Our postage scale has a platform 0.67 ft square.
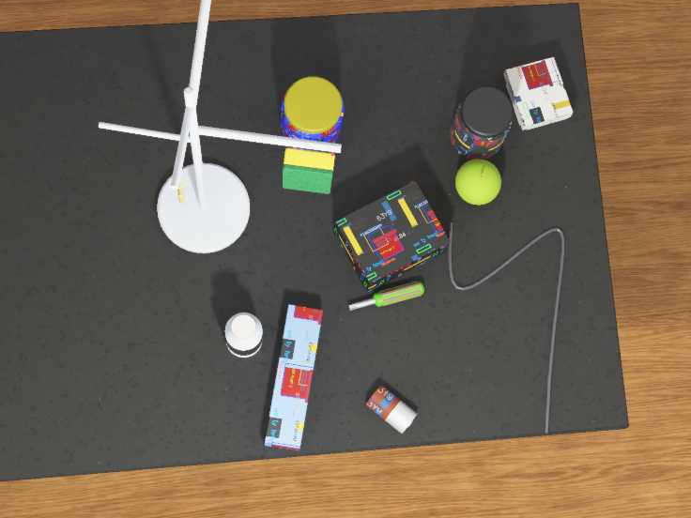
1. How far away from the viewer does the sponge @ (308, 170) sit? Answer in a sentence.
Seen from the camera, the sponge @ (308, 170) lies at a depth of 6.3 ft.
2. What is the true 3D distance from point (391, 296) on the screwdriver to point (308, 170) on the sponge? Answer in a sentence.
The 3D distance between point (391, 296) on the screwdriver and point (308, 170) on the sponge comes to 1.2 ft.
